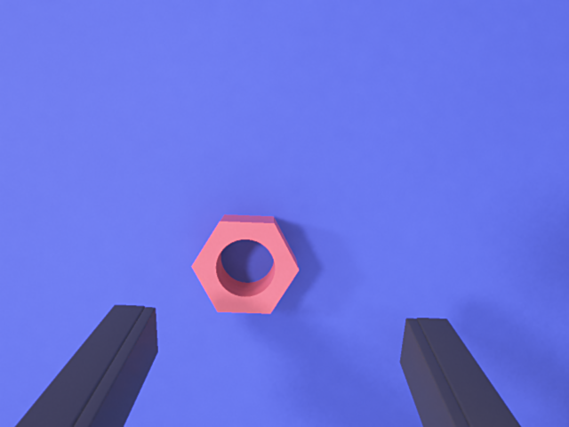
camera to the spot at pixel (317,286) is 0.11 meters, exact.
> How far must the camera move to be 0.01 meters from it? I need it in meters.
Going by the figure you gave, it's 0.1 meters.
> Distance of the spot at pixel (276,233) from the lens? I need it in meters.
The depth is 0.097 meters.
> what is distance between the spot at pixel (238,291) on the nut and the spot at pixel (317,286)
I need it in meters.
0.02 meters
